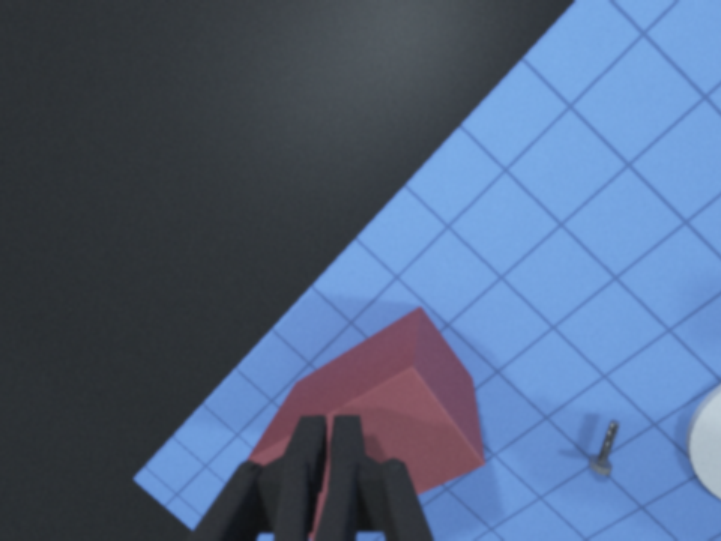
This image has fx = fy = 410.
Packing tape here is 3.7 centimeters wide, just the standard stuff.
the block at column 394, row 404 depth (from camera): 17.6 centimeters.
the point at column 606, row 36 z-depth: 19 centimeters.
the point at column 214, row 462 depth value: 30.1 centimeters.
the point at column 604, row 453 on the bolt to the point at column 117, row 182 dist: 109.5 centimeters.
